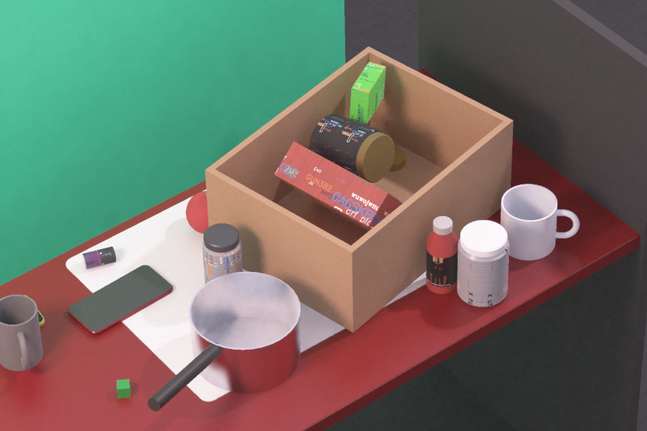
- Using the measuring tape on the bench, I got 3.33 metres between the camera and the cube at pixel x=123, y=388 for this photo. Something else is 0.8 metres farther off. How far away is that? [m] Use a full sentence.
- That would be 4.13 metres.
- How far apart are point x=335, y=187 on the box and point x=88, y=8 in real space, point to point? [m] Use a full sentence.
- The distance from point x=335, y=187 on the box to point x=88, y=8 is 0.45 metres.
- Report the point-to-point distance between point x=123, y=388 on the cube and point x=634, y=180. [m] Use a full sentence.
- Taking depth into account, point x=123, y=388 on the cube and point x=634, y=180 are 0.73 metres apart.
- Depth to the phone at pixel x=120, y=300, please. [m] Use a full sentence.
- Seen from the camera, the phone at pixel x=120, y=300 lies at a depth of 3.46 metres.
